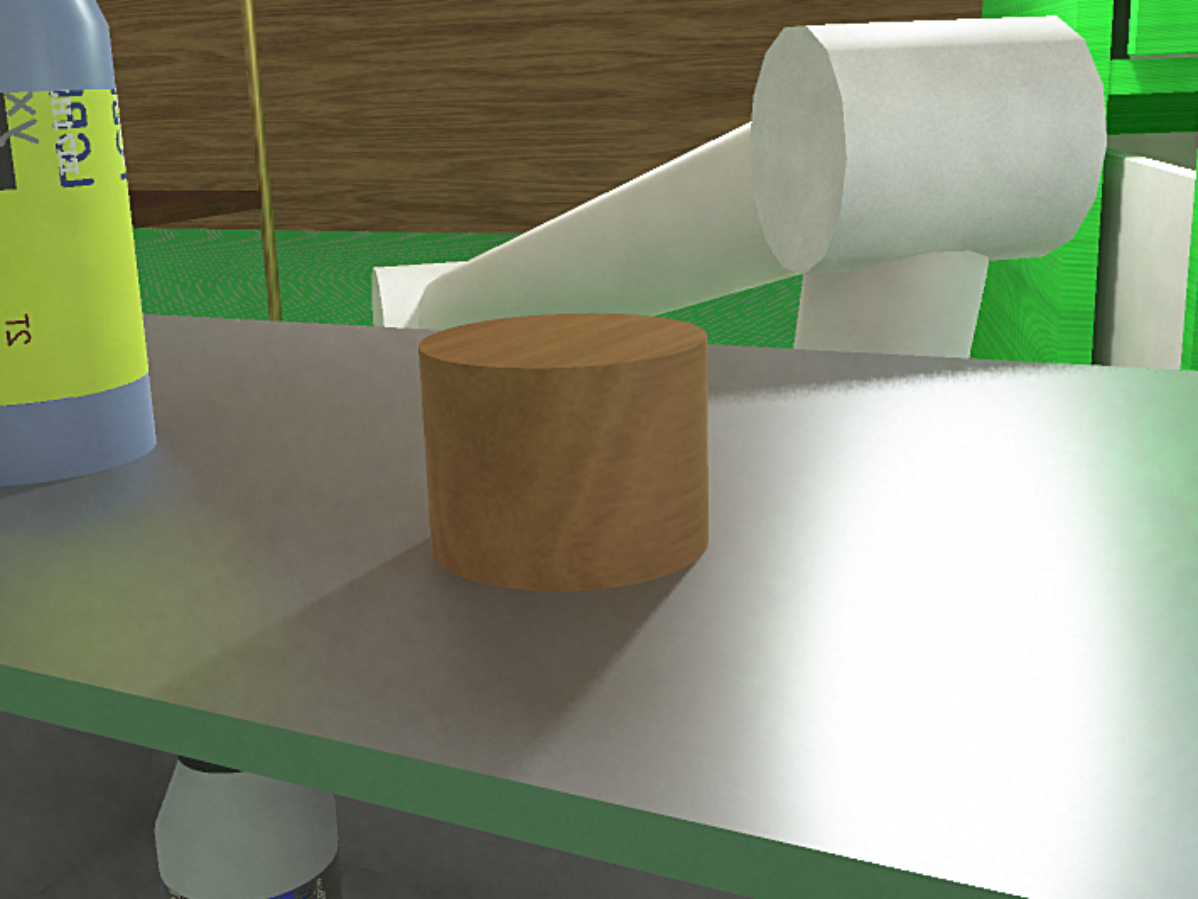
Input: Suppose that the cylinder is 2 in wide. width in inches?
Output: 2 in
